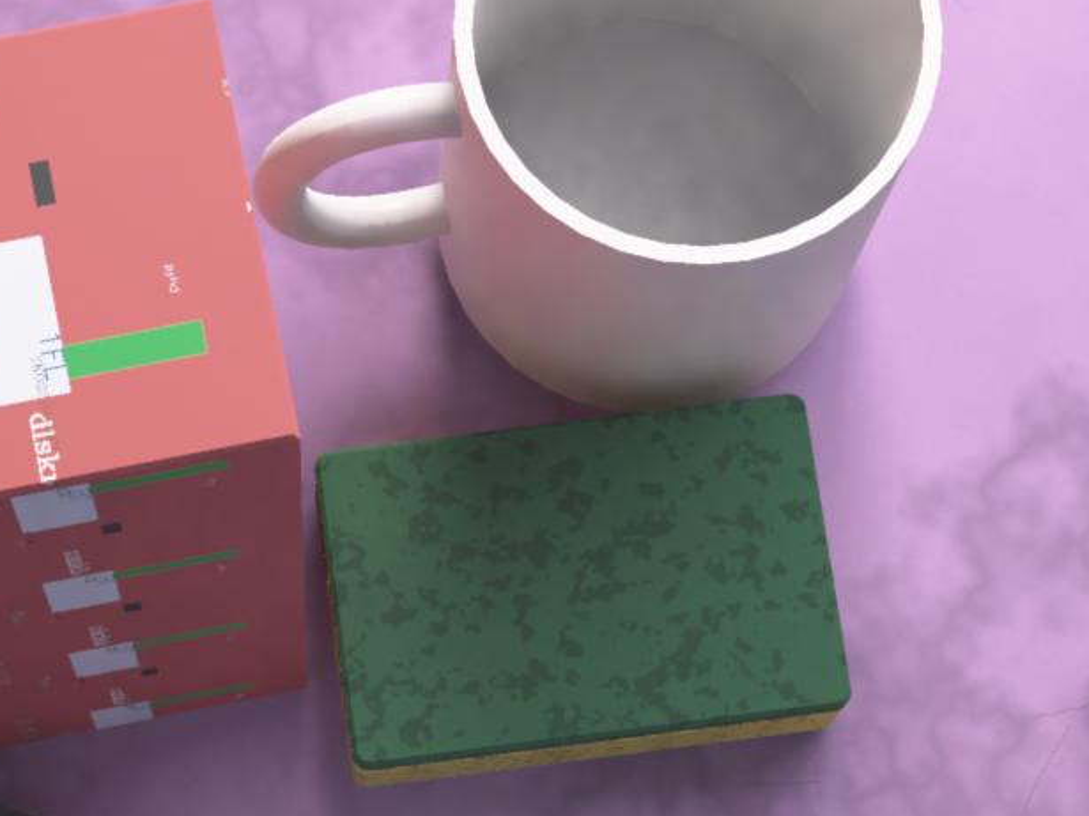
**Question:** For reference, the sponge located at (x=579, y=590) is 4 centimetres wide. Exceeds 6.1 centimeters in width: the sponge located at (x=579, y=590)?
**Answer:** No.

